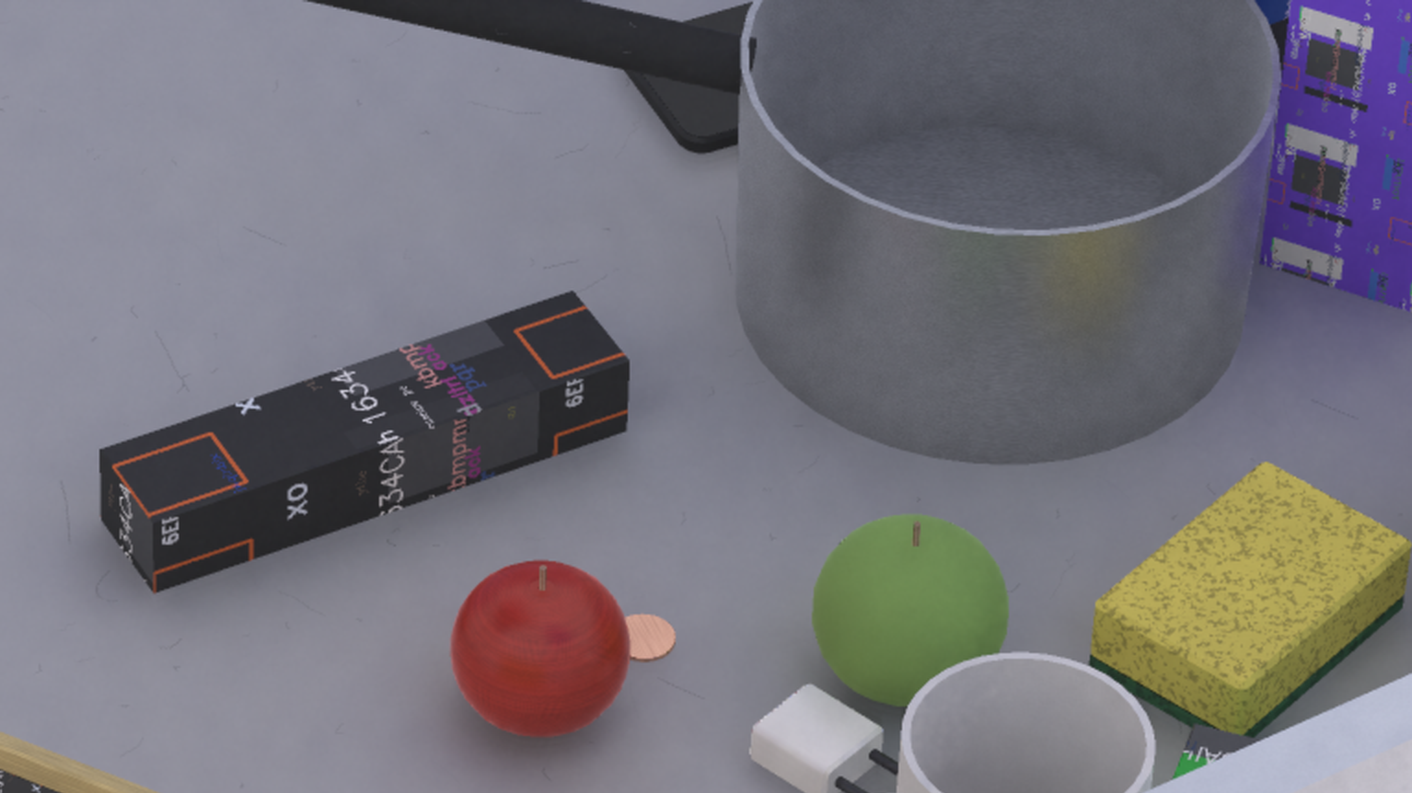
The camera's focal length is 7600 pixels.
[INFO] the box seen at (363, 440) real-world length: 0.2 m.
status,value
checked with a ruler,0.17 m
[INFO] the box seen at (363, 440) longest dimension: 0.17 m.
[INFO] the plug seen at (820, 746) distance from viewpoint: 2.25 m.
